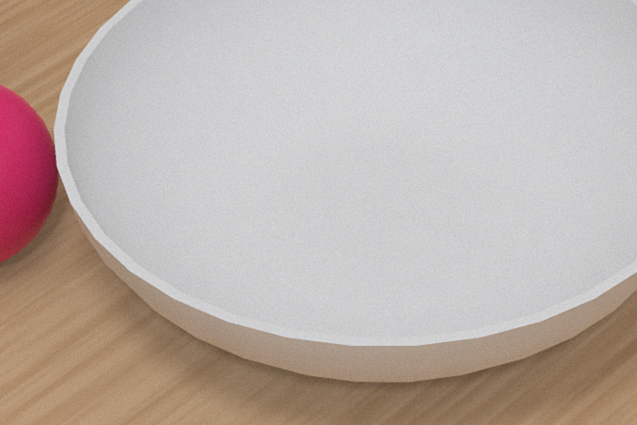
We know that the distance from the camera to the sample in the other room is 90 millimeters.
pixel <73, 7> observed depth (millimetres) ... 685
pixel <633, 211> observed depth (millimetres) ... 574
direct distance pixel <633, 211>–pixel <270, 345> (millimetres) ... 129
